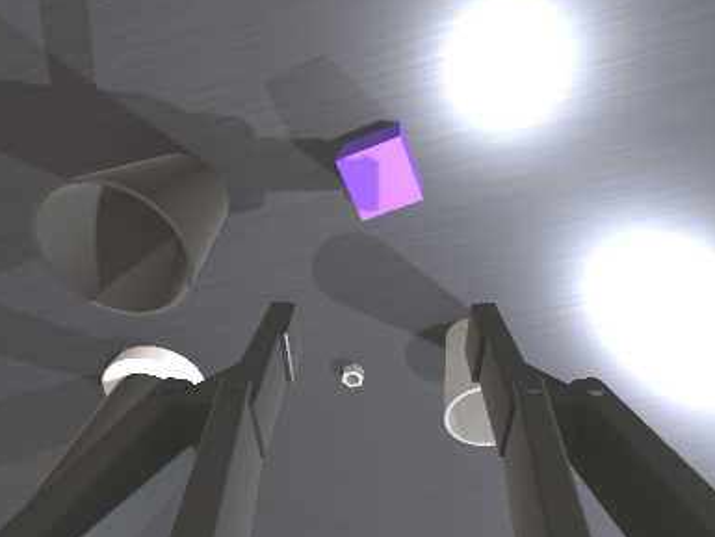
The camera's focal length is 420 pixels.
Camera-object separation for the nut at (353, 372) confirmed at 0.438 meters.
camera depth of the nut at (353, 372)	0.438 meters.
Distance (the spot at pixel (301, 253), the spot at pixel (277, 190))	0.061 meters.
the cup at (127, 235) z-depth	0.339 meters.
